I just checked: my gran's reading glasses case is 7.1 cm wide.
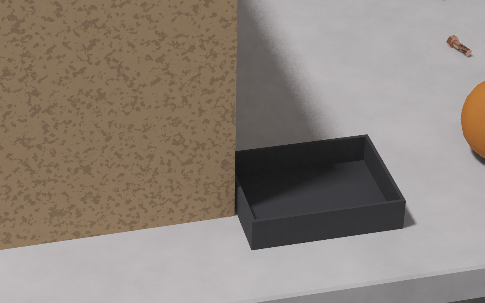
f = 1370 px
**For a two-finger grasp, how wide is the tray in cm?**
Around 11.5 cm across.

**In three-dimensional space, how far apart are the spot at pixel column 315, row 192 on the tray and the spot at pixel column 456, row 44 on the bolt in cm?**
The distance is about 24.9 cm.

